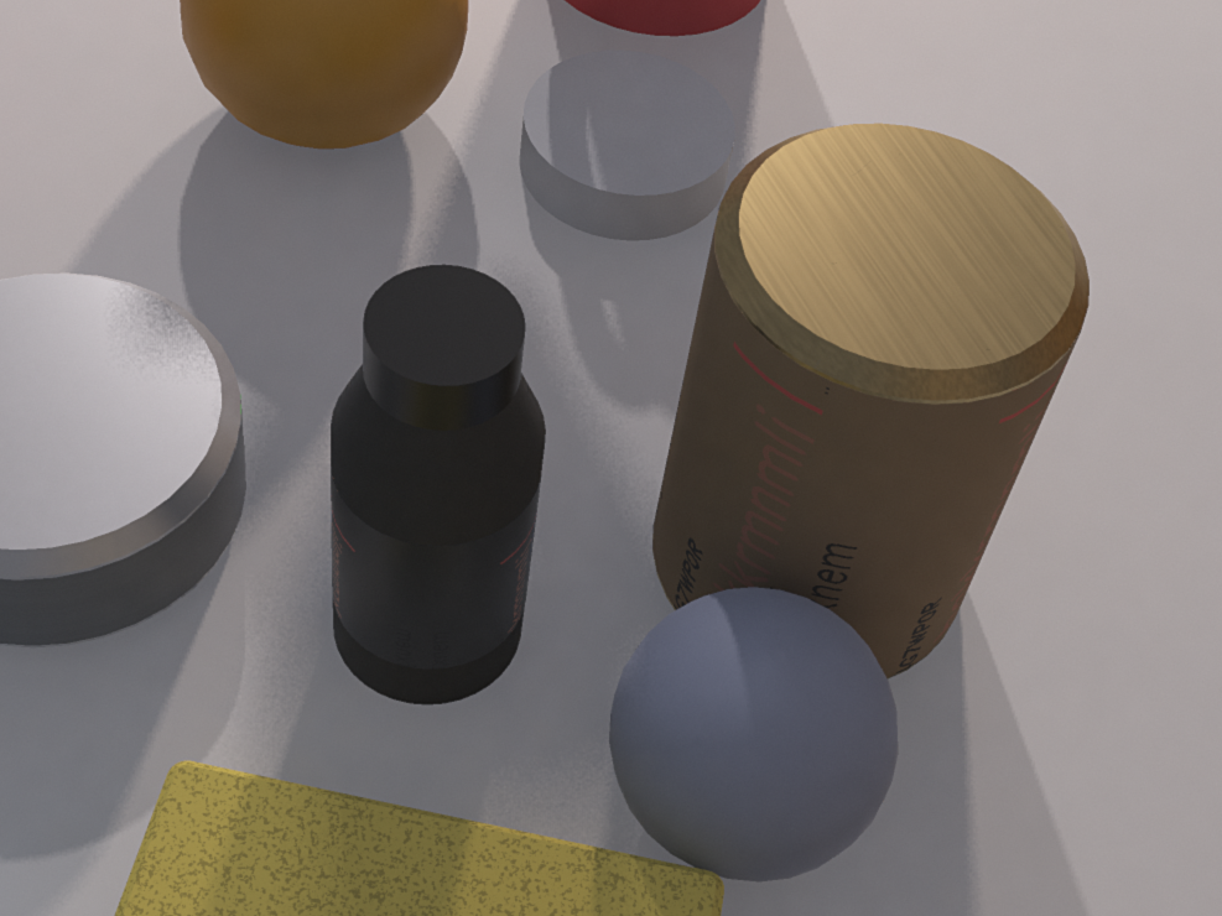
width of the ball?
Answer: about 5.7 cm
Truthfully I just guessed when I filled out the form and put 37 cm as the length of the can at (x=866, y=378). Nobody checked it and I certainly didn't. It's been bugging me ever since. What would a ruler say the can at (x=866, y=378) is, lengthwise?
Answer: about 9.9 cm
